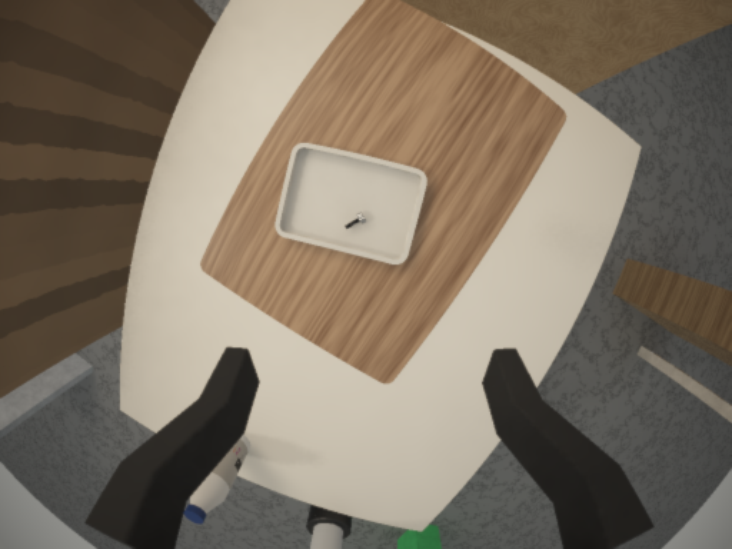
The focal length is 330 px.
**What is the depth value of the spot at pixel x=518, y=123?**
14.6in

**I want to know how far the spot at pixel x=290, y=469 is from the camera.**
19.7in

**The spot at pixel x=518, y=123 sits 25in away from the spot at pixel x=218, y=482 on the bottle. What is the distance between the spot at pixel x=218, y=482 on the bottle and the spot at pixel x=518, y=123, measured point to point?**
25in

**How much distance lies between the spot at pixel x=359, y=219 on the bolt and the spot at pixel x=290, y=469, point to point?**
17.2in

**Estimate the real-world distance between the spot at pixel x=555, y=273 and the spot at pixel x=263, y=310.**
16in

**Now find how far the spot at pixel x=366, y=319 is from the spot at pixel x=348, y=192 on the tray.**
6.5in

